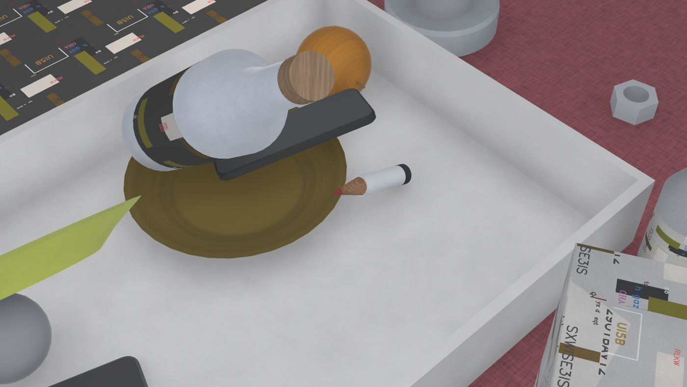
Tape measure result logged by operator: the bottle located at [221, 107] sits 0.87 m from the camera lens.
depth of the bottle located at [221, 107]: 0.87 m.
